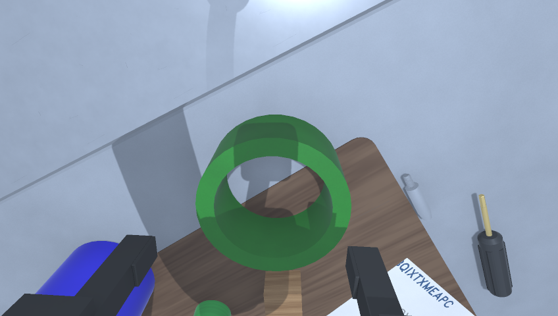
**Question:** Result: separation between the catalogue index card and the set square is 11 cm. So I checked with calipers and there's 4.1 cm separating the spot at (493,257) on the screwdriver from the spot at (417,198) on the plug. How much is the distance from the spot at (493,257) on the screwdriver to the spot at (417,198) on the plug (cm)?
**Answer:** The segment joining the spot at (493,257) on the screwdriver and the spot at (417,198) on the plug has a length of 4.1 centimetres.

